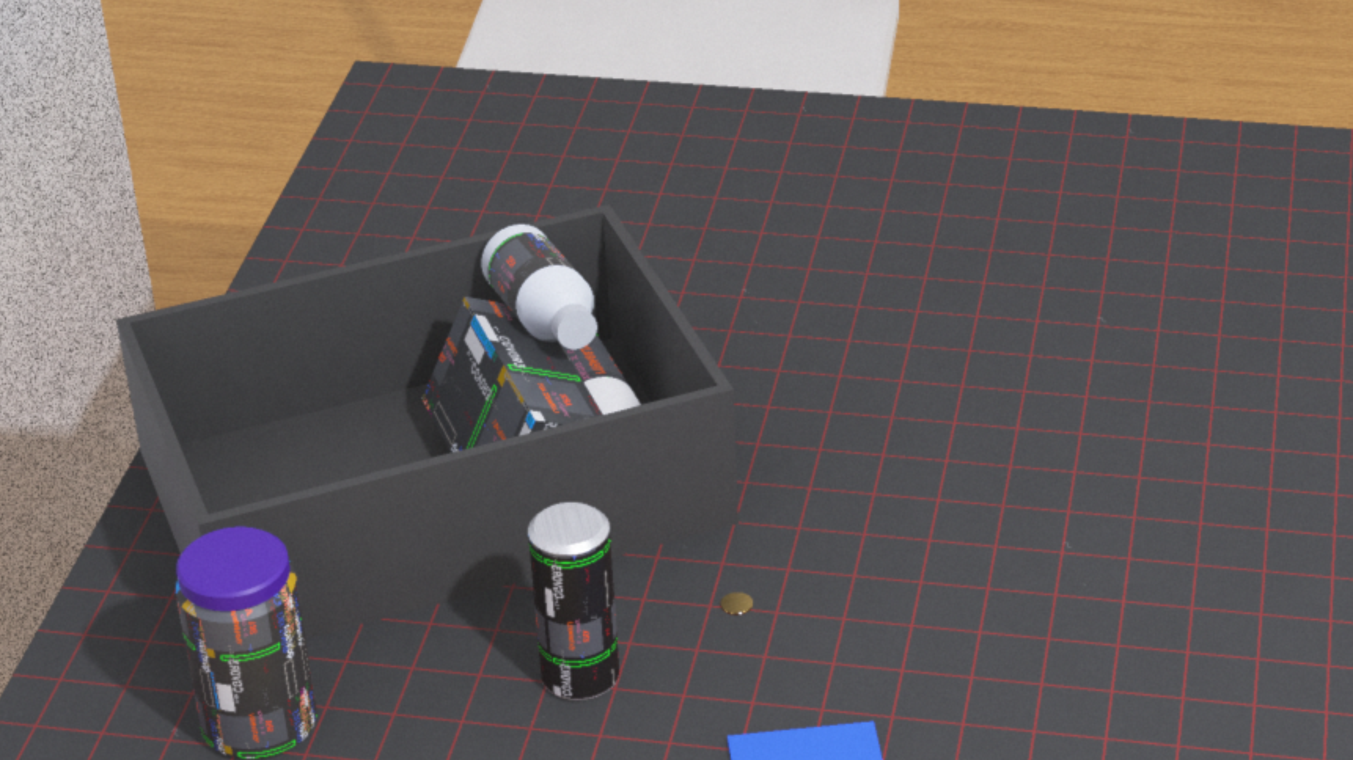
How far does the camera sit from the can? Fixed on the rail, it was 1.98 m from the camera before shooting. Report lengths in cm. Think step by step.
Depth: about 198.0 cm (from the question)
Answer: 198.0 cm
